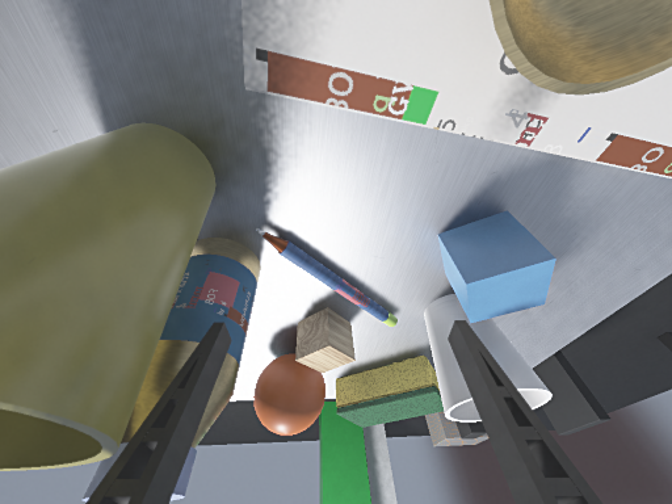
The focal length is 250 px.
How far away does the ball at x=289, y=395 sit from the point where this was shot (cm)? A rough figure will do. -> The distance from the camera to the ball at x=289, y=395 is 21 cm.
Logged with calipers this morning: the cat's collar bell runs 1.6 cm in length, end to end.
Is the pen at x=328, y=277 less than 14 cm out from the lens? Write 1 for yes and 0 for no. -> 0
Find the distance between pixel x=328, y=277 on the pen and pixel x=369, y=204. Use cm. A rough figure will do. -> A straight line from pixel x=328, y=277 on the pen to pixel x=369, y=204 would be 6 cm long.
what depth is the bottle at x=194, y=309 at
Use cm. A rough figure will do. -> Measured from the camera, the bottle at x=194, y=309 is 12 cm away.
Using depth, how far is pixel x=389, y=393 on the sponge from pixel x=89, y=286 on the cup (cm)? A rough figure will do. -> Measured in 3D, the distance from pixel x=389, y=393 on the sponge to pixel x=89, y=286 on the cup is 28 cm.
